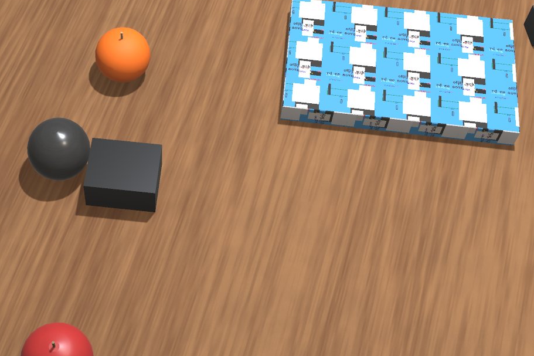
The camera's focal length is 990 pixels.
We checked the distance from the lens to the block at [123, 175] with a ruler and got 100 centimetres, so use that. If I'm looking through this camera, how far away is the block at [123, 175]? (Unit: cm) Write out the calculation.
Depth = 100.0 cm, as given
So the depth is 100.0 cm.
